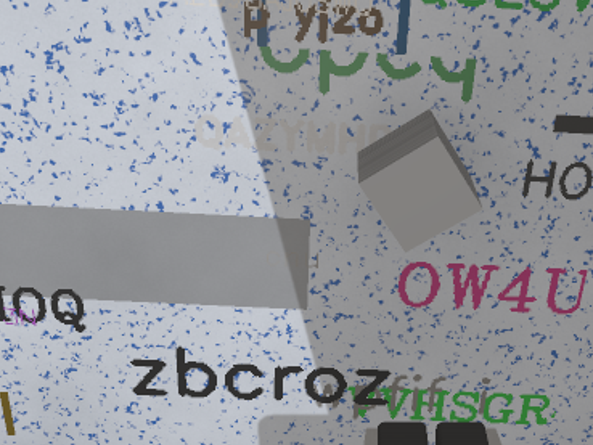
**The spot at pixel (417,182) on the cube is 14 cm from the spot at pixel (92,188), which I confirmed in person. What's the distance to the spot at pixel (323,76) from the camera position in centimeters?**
31 cm

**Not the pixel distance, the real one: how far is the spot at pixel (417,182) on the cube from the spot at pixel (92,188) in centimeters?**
14 cm

